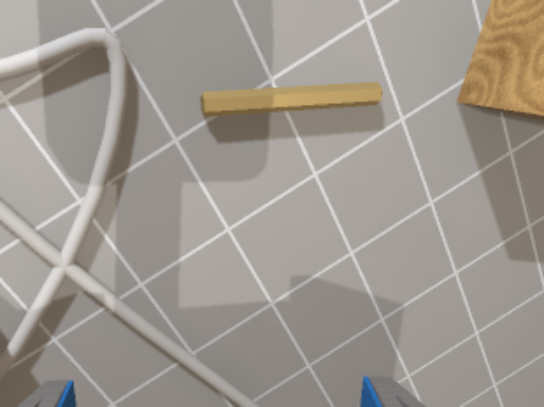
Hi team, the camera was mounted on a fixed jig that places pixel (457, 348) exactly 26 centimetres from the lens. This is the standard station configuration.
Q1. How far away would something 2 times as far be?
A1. 52 centimetres

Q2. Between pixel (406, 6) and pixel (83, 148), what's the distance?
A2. 12.4 centimetres

